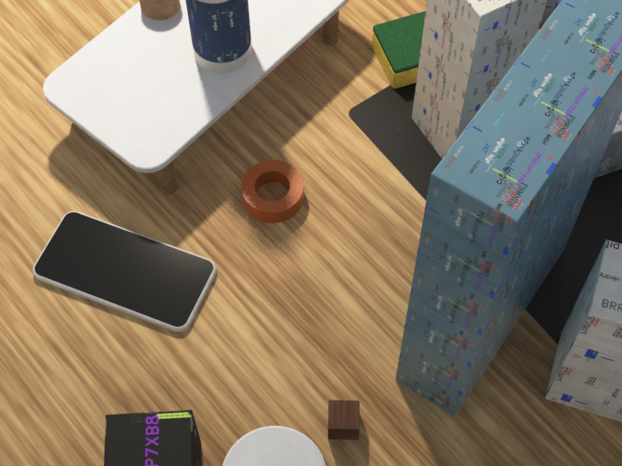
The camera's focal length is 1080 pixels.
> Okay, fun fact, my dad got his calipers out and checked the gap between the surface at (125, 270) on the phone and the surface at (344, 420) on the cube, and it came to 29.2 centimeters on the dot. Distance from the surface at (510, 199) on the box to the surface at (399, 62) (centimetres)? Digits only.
54
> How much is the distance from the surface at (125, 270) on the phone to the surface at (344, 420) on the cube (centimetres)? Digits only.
29.2
